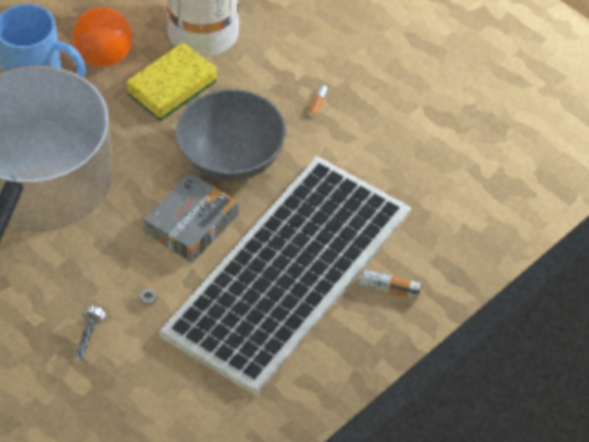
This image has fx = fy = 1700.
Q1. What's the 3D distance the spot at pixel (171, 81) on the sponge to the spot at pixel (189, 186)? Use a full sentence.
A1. From the spot at pixel (171, 81) on the sponge to the spot at pixel (189, 186) it is 0.16 m.

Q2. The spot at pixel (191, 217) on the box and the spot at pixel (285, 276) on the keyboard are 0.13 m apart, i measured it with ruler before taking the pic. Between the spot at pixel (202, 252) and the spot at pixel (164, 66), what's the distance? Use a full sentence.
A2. As the crow flies, the spot at pixel (202, 252) to the spot at pixel (164, 66) is 0.27 m.

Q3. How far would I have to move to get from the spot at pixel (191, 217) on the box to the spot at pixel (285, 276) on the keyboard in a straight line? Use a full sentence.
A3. A straight line from the spot at pixel (191, 217) on the box to the spot at pixel (285, 276) on the keyboard would be 0.13 m long.

